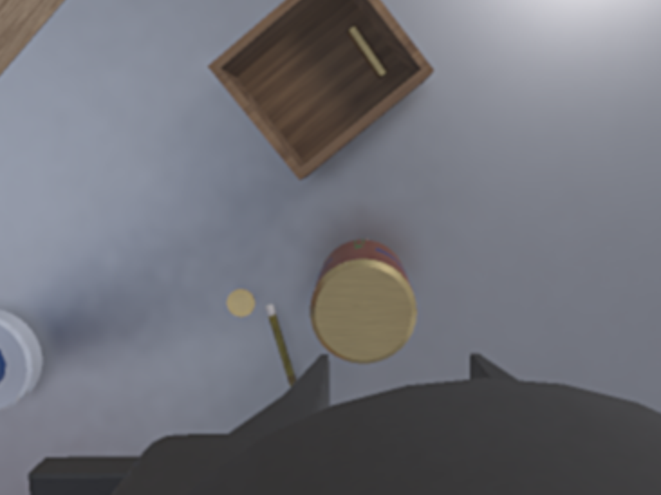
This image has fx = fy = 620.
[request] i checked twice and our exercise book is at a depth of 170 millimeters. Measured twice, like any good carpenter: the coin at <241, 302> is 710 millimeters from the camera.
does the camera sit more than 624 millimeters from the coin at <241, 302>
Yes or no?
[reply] Yes
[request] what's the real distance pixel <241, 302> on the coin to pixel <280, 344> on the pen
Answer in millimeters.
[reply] It comes to 66 millimeters.
